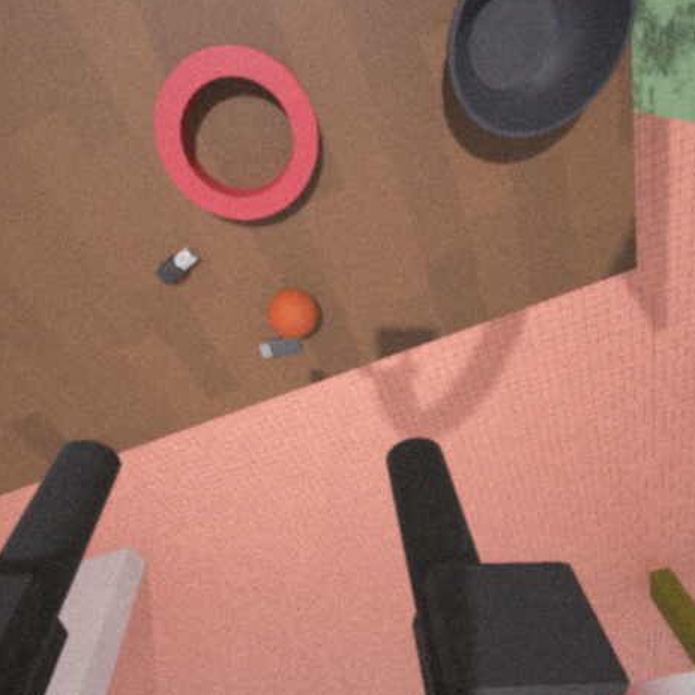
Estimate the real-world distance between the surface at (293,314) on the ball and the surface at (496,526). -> 2.17 meters
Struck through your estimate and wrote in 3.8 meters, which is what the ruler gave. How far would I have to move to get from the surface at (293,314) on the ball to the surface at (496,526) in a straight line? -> 3.8 meters
